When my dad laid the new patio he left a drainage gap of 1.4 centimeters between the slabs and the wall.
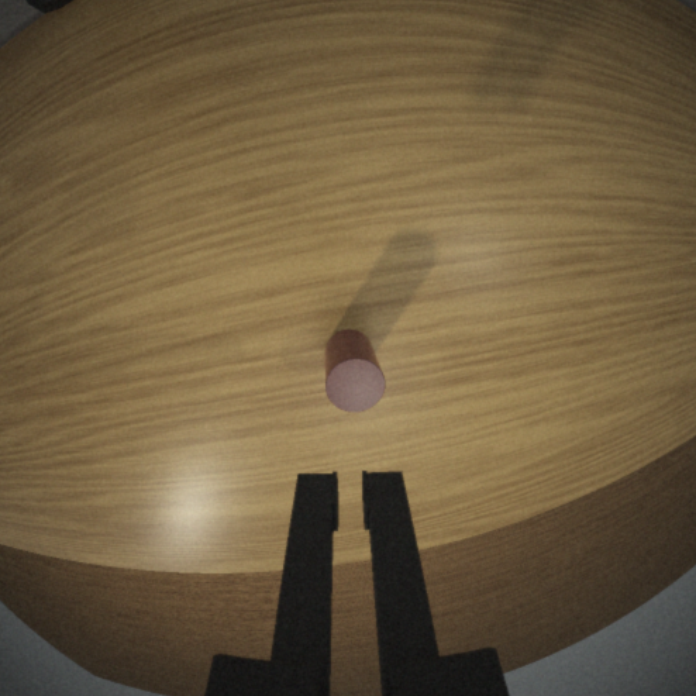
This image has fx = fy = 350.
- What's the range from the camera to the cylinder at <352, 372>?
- It's 18 centimeters away.
